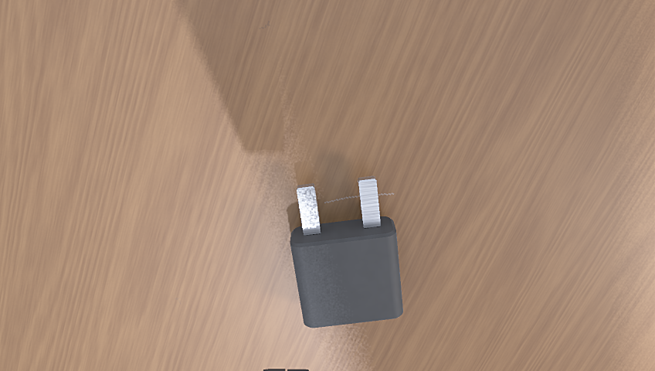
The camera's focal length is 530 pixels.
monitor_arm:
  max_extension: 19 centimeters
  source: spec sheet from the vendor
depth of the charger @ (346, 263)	19 centimeters.
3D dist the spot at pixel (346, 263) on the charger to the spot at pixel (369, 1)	9 centimeters.
